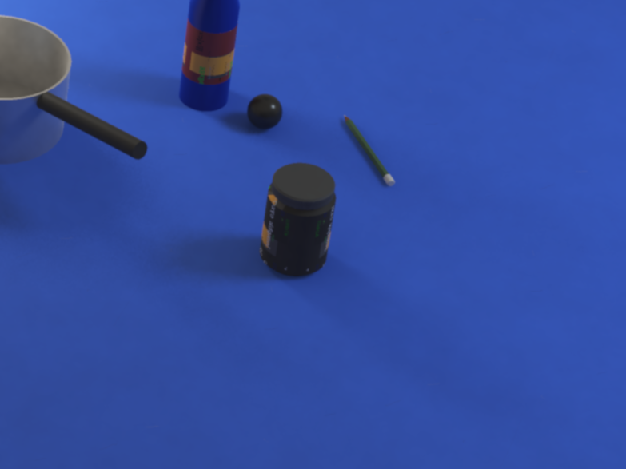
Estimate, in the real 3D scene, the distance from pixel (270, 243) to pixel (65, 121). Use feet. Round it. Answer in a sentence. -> It's about 1 foot.
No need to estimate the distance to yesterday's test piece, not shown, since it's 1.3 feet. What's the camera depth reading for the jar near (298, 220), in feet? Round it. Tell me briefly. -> Roughly 11 feet.
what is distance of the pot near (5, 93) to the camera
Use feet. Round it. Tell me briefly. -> Looks like 12 feet.
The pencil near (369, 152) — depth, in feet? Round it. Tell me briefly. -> Depth: 12 feet.
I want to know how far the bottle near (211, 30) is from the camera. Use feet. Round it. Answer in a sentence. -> Its depth is about 12 feet.
